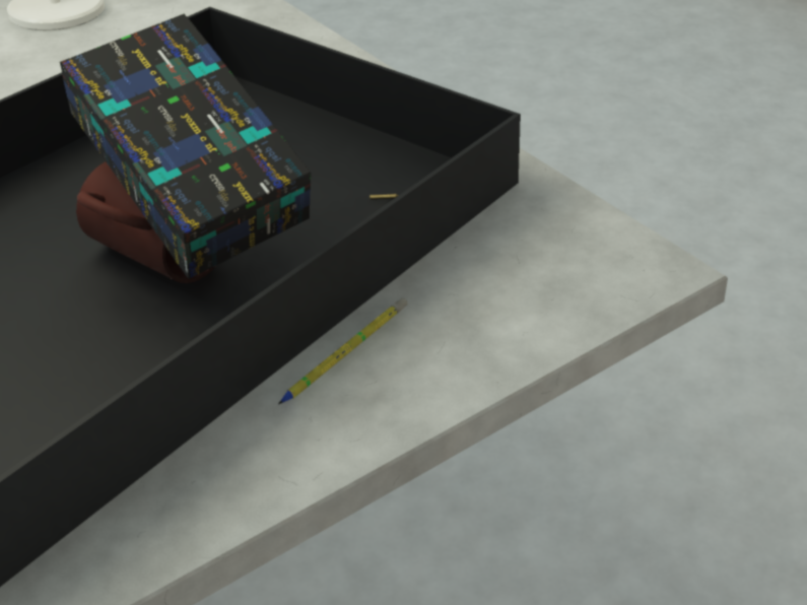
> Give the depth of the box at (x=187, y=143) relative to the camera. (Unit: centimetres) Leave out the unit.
87.4
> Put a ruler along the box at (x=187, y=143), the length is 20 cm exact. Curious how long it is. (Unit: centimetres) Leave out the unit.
20
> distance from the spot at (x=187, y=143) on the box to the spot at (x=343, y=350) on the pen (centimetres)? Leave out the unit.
19.6
